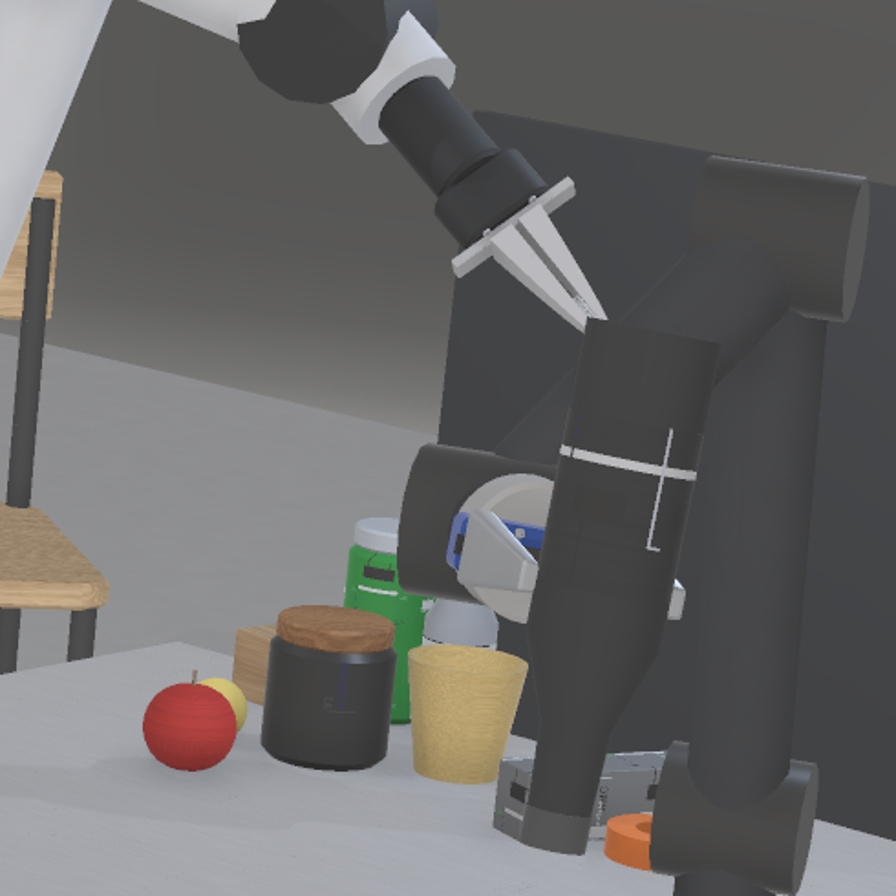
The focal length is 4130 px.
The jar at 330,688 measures 0.08m across.
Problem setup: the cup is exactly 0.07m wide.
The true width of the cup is 0.07m.
